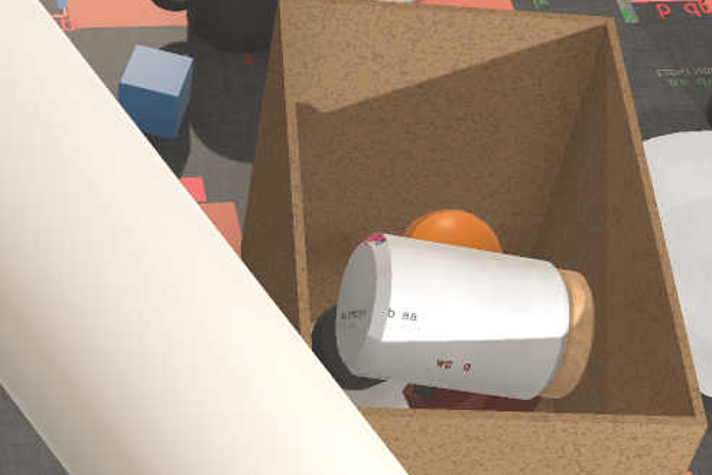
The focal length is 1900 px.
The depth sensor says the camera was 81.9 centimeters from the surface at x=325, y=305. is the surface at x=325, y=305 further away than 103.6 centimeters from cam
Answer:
no
